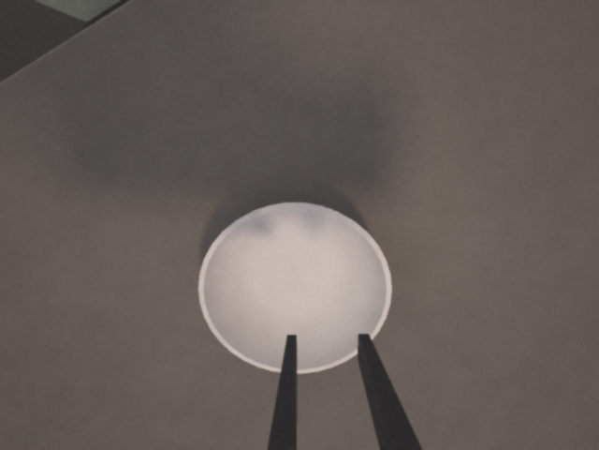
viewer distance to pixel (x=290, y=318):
23.3cm
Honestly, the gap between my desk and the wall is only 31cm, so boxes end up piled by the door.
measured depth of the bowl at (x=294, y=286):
22.8cm
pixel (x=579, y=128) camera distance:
19.8cm
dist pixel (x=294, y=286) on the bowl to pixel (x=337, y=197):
6.8cm
